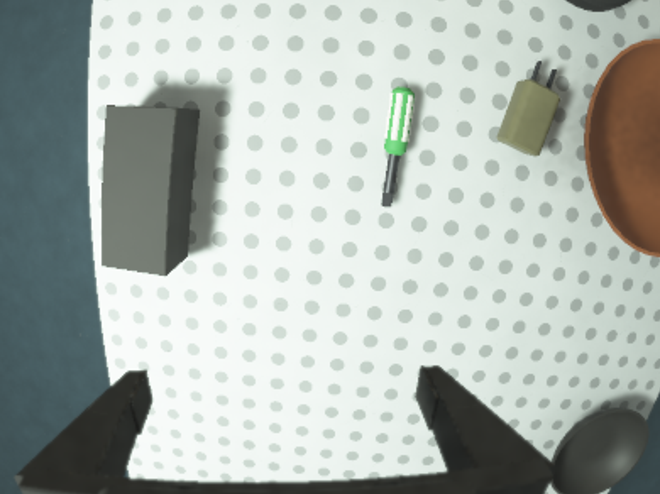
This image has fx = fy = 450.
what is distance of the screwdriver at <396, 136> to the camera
approx. 29.3 cm
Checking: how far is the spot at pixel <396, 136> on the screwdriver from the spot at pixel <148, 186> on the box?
approx. 16.6 cm
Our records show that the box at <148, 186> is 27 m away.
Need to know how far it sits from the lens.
Roughly 27.4 cm. The 27 m figure must have the wrong number or unit.
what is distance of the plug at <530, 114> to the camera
approx. 27.5 cm
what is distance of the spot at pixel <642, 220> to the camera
approx. 30 cm
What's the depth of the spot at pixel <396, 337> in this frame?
approx. 34.9 cm
